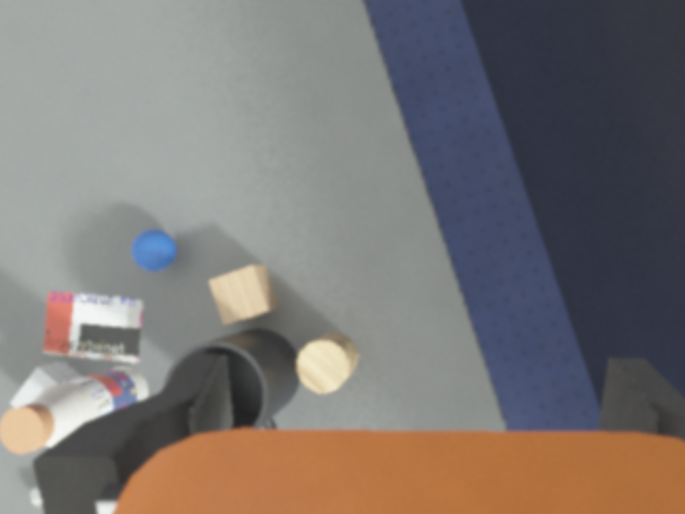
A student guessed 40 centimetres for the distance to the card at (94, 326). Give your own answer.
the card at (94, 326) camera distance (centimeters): 54.7
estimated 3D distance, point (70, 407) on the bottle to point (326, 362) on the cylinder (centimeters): 17.9
